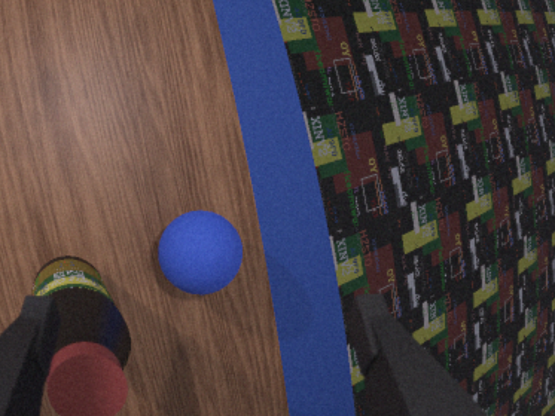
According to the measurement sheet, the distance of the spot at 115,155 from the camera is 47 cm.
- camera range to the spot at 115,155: 47 cm
